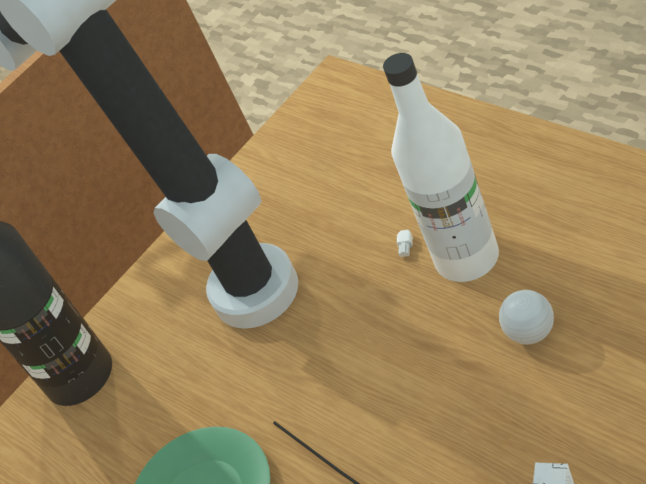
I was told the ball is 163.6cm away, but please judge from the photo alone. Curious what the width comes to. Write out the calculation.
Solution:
Distance from the camera: about 121.1 cm
Opposite edges: (506, 297), (545, 335)
Span in pixels = sqrt((545 - 506)^2 + (335 - 297)^2) = 54 px
Focal length: about 1170 px
Actual span = distance from the camera * span in pixels / focal length = 121.1 * 54 / 1170 = 5.6 cm
